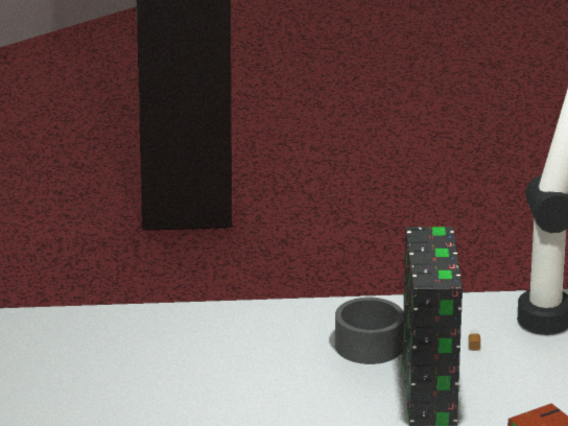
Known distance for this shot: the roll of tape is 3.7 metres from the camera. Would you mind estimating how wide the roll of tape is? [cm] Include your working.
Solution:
Distance ≈ 370.0 cm (given)
Edges: (335, 330), (402, 330)
Apparent size = 402 − 335 = 67 px
Focal length ≈ 3120 px
True size = distance × apparent size ÷ focal length = 370.0 × 67 ÷ 3120 = 7.9 cm
